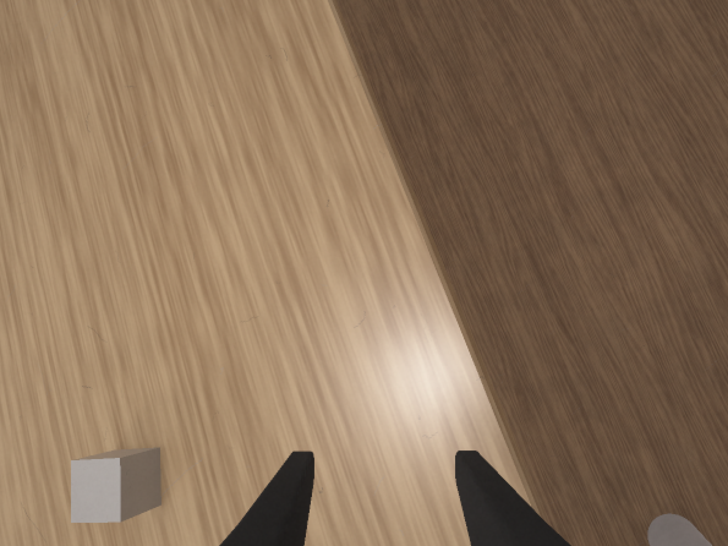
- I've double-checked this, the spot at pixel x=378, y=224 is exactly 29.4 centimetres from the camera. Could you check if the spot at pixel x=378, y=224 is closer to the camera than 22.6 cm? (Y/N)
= N
